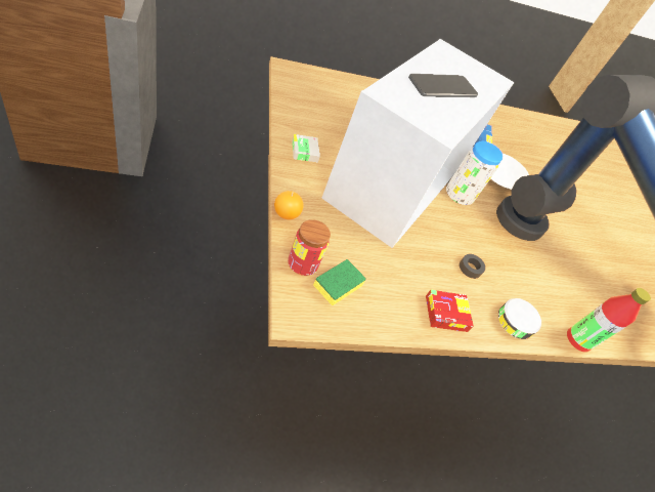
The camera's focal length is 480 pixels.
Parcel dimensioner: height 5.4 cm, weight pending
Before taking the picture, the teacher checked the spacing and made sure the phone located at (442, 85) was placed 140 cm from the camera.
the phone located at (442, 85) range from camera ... 140 cm.
